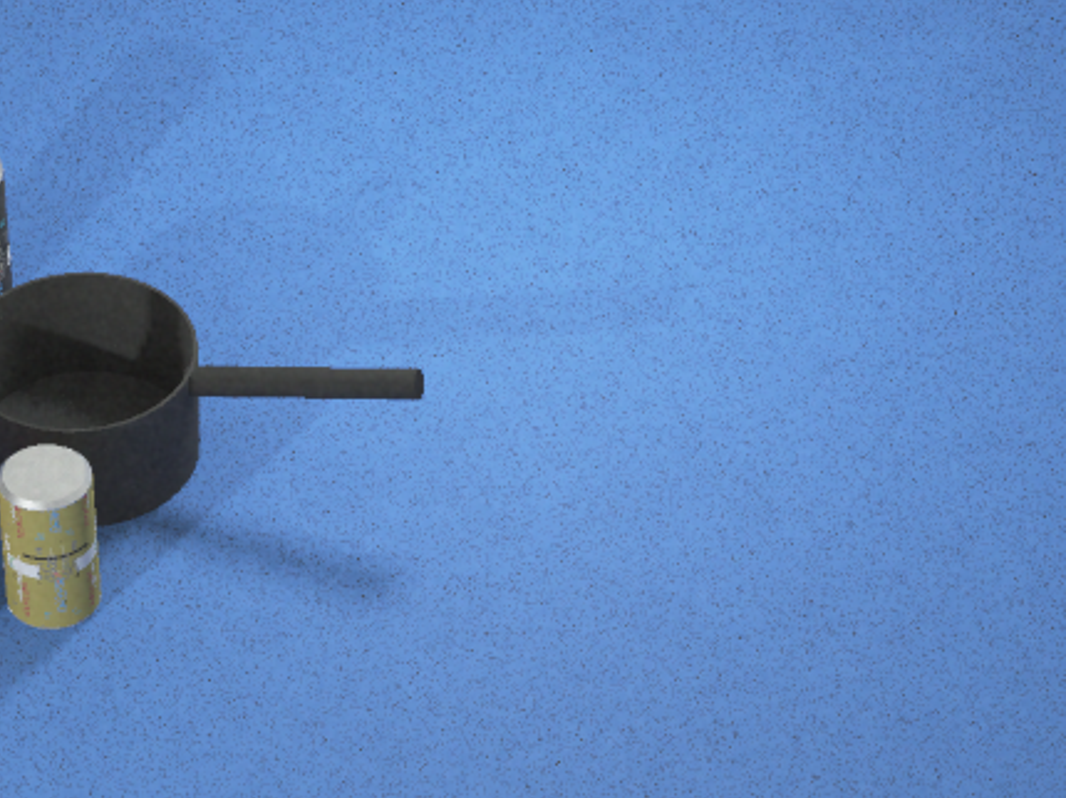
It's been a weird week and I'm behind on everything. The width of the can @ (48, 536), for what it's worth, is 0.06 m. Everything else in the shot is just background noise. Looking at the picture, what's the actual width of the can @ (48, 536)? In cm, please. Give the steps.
Real span = 6.0 cm (as stated)
There's nothing to calculate: the width is 6.0 cm.
